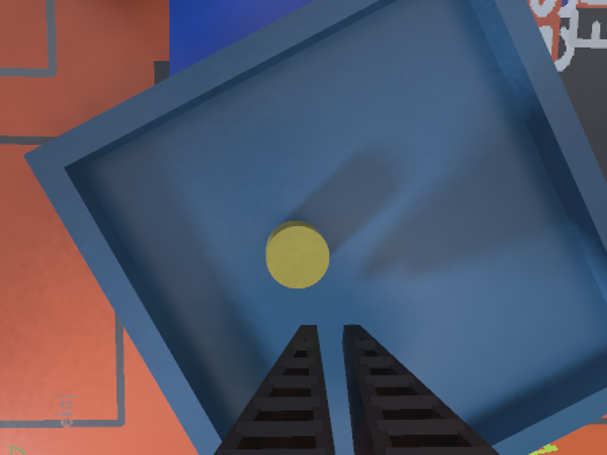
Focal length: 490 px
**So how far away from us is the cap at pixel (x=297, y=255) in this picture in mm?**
Approximately 134 millimeters.

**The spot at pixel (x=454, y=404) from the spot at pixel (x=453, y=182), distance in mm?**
Estimated: 71 millimeters.

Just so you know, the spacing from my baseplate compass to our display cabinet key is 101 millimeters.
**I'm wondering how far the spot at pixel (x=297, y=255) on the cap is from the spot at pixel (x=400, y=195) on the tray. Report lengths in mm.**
Somewhere around 39 millimeters.

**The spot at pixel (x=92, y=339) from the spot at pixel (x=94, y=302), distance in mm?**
Just about 12 millimeters.

